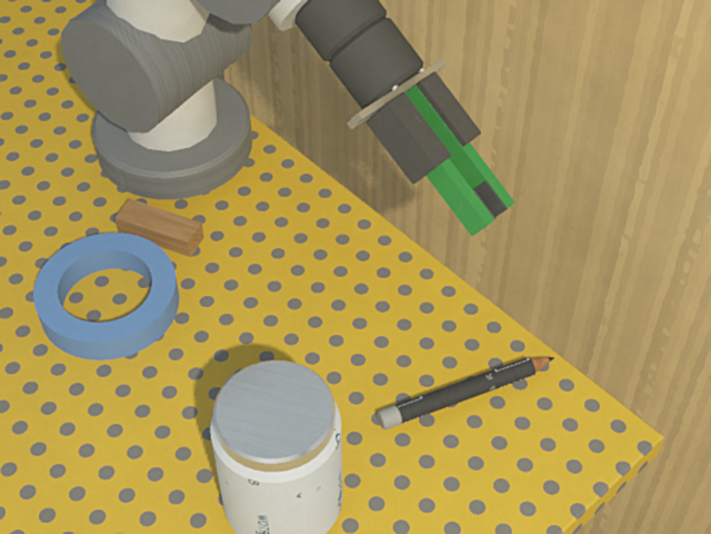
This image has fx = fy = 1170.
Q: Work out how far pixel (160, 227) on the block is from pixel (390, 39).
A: around 27.6 cm
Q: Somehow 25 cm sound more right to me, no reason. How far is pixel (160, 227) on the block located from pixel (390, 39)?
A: around 27.6 cm
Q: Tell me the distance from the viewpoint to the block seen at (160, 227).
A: around 98.9 cm
